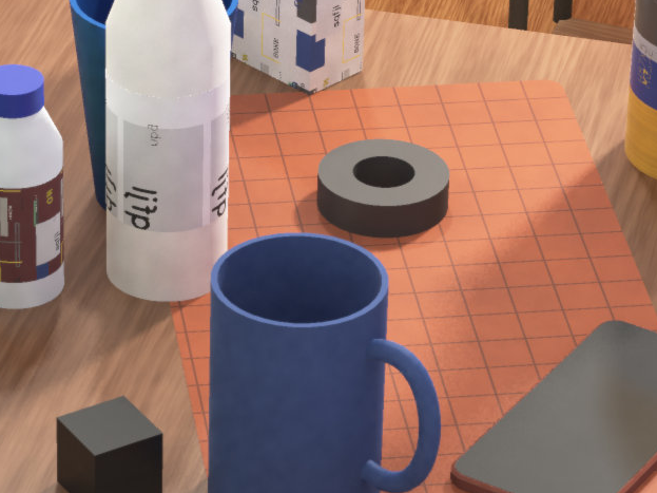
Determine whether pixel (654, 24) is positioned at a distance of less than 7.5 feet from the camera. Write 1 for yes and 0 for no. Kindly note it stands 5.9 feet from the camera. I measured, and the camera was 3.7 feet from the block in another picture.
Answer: 1
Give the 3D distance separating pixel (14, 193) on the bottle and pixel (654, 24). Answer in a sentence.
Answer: A string stretched from pixel (14, 193) on the bottle to pixel (654, 24) would measure 1 foot.
